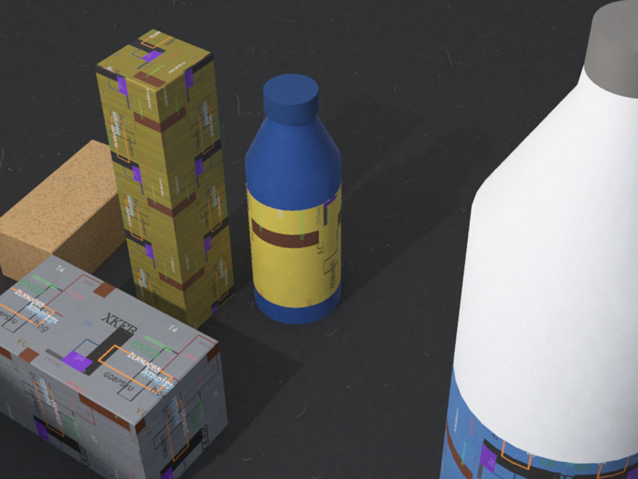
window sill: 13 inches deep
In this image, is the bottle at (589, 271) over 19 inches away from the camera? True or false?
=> False
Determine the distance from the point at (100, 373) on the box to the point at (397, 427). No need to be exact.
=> approx 7 inches
